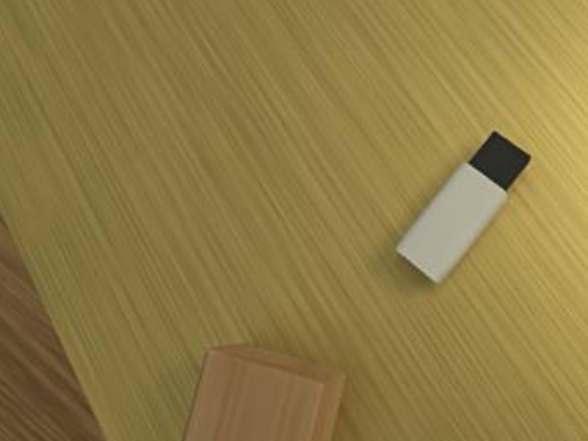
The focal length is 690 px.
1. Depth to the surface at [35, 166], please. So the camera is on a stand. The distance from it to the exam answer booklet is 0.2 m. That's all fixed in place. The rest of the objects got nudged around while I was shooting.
0.286 m
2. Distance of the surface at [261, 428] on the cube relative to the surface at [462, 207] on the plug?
0.091 m
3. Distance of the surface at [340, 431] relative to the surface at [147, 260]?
0.093 m
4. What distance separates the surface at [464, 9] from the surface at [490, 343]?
0.118 m
